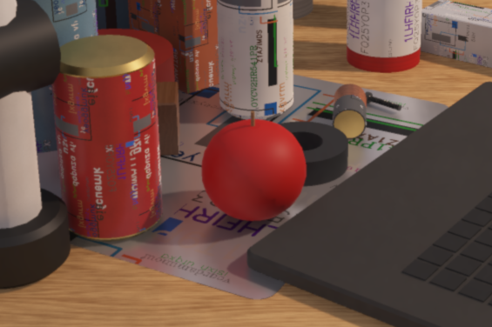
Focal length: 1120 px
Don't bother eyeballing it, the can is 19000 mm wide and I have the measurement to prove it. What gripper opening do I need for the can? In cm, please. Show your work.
19000 mm can't be right, so I'll go by the picture.
Depth ~ 71.3 cm
Opposite edges: (57, 140), (158, 135)
Size in the image = sqrt((158 - 57)**2 + (140 - 135)**2) = 101 px
Real size = depth * size in the image / focal length = 71.3 * 101 / 1120 = 6.4 cm
